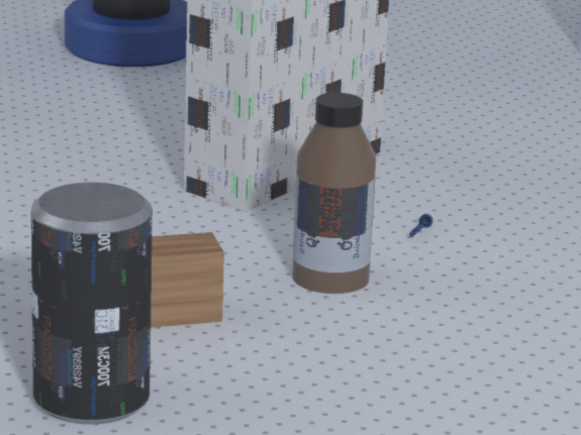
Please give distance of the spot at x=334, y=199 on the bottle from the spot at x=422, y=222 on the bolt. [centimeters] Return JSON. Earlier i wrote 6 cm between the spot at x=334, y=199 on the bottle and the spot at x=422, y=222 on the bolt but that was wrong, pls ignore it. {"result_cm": 14}
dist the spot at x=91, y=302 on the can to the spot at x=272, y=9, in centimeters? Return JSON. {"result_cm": 35.7}
